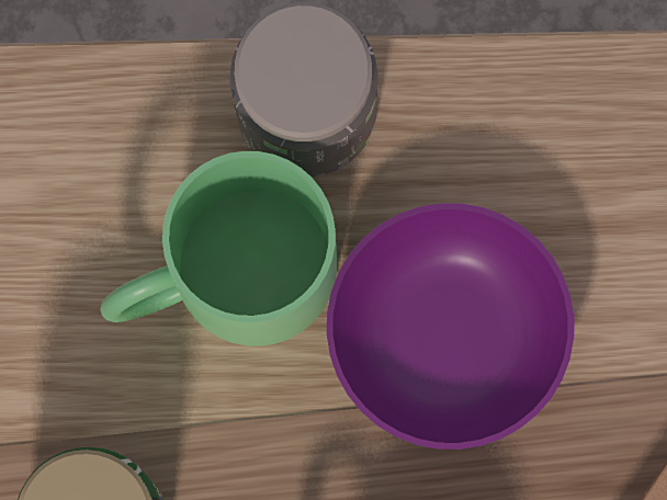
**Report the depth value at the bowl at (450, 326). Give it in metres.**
1.63 metres

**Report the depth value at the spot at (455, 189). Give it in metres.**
1.64 metres

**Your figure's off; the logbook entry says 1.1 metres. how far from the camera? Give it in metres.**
1.1 metres

